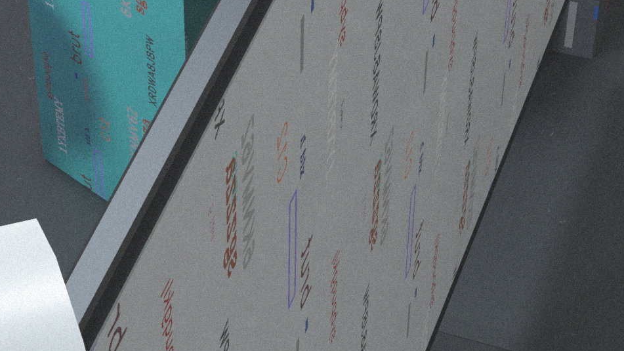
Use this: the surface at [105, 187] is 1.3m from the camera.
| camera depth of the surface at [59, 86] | 1.27m |
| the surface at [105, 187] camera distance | 1.3m |
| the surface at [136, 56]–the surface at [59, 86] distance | 0.087m |
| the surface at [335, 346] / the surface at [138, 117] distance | 0.414m |
